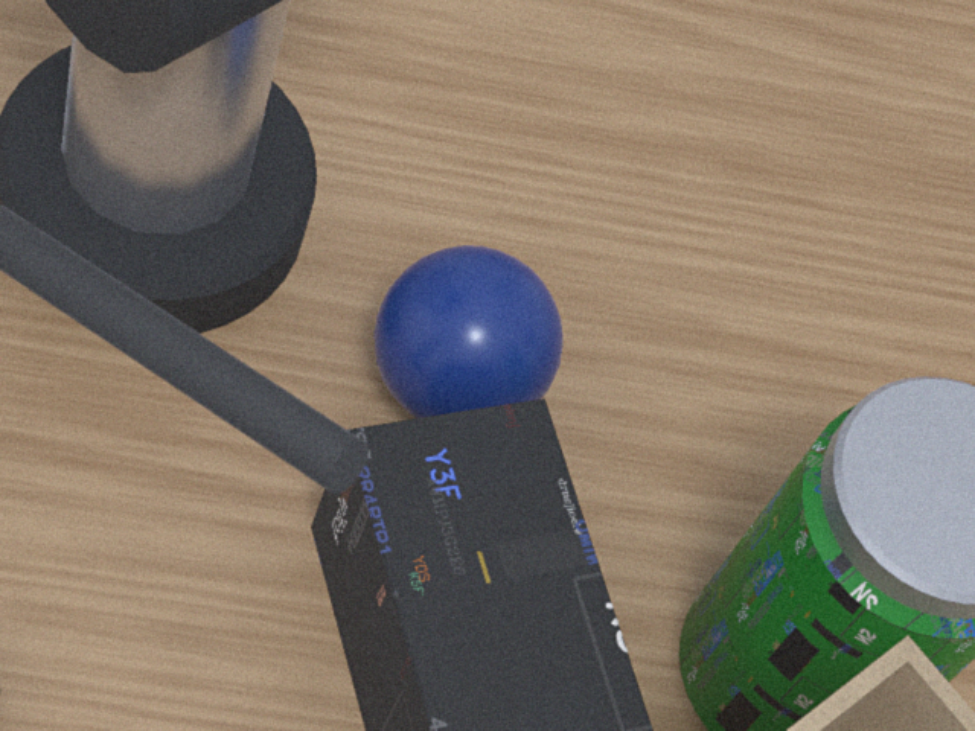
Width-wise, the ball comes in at 6.5 cm.
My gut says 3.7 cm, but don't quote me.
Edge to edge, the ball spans 6.5 cm.
